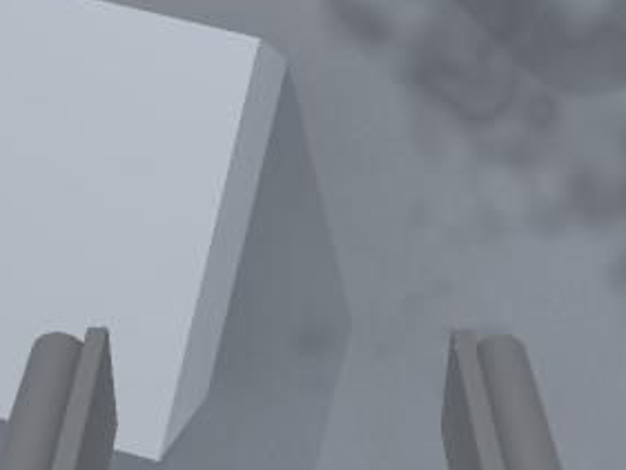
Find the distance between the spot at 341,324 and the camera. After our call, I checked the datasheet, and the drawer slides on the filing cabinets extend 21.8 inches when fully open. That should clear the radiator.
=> 5.8 inches
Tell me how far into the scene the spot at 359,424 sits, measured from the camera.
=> 5.9 inches
